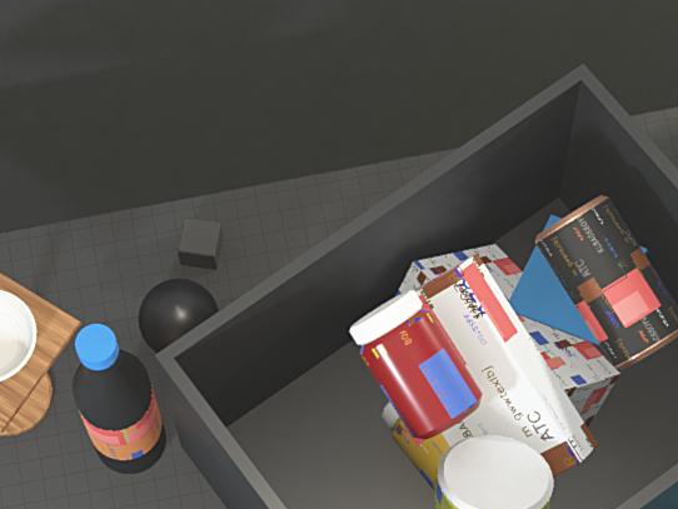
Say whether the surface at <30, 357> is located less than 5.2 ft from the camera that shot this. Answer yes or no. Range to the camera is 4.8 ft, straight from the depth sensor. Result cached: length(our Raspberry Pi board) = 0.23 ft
yes
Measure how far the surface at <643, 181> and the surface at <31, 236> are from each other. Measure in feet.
1.6
